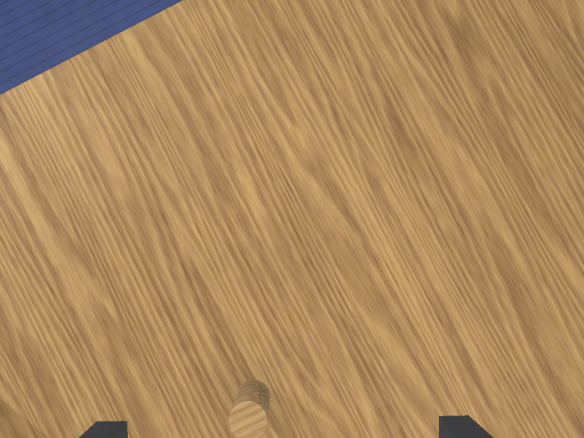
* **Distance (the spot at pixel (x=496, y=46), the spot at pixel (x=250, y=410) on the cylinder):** 34.7 cm
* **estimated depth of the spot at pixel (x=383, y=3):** 36.7 cm
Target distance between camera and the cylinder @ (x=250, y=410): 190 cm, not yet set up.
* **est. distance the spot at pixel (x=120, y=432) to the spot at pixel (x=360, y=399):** 25.8 cm
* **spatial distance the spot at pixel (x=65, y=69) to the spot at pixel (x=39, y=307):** 19.7 cm
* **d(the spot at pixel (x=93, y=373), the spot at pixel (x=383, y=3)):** 38.7 cm
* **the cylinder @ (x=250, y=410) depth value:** 31.3 cm
